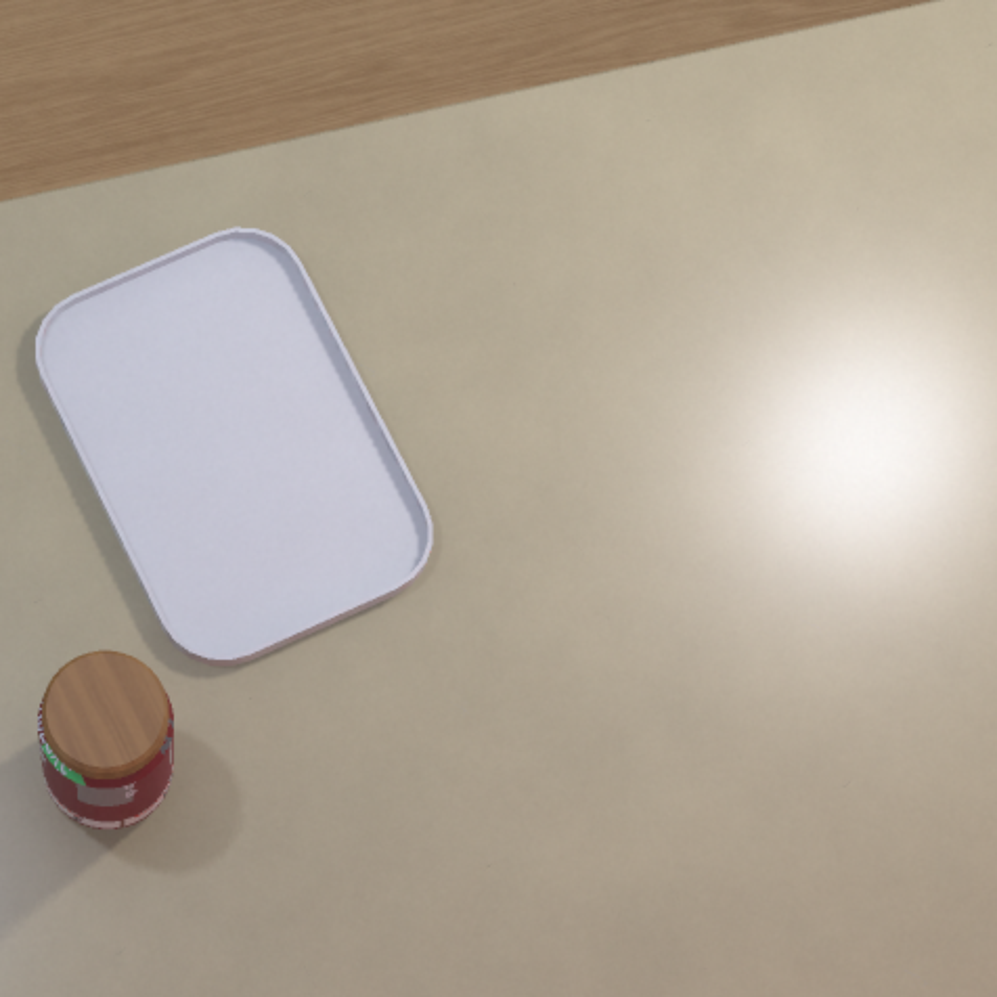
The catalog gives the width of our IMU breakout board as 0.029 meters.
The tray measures 0.14 meters across.
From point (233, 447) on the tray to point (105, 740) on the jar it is 0.2 meters.
